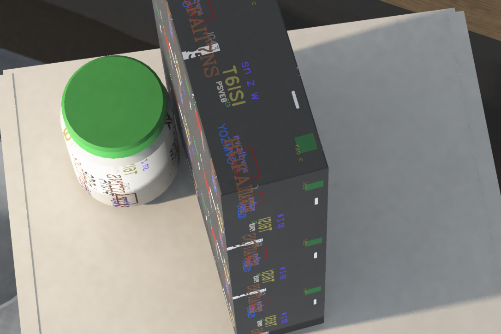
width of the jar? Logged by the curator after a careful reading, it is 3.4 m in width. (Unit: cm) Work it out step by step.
3.4 m can't be right, so I'll go by the picture.
Distance from the camera: about 123.0 cm
Edge pixels: (66, 144), (174, 117)
Size in the image = sqrt((174 - 66)^2 + (144 - 117)^2) = 111 px
Focal length: about 1970 px
True size = distance from the camera * size in the image / focal length = 123.0 * 111 / 1970 = 6.9 cm
